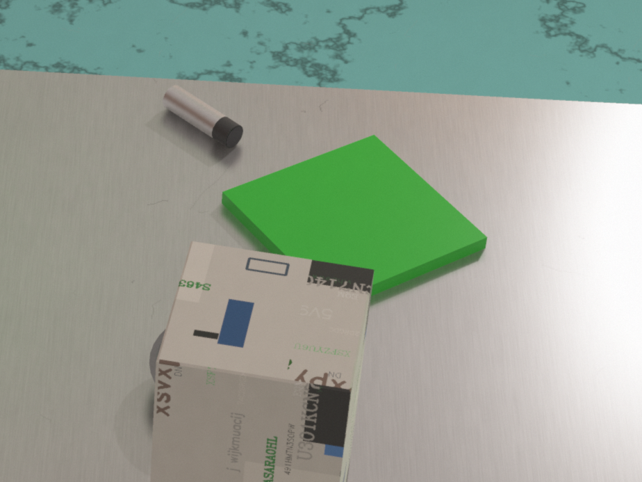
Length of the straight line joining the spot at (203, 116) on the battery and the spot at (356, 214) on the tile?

About 0.111 m.

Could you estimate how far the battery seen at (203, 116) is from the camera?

About 1.277 m.

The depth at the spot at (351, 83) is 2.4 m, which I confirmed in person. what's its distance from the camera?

2.4 m.

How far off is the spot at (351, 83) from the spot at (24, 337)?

About 1.279 m.

